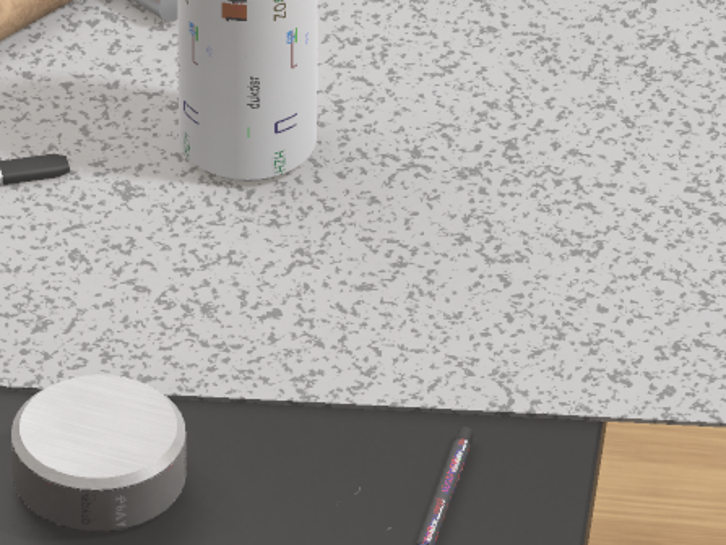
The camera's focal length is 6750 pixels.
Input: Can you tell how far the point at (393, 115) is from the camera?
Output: Around 3.53 m.
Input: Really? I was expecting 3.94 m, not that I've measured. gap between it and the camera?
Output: Around 3.53 m.
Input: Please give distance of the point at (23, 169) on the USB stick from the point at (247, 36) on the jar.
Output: Around 0.15 m.
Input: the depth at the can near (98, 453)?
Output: Around 3.27 m.
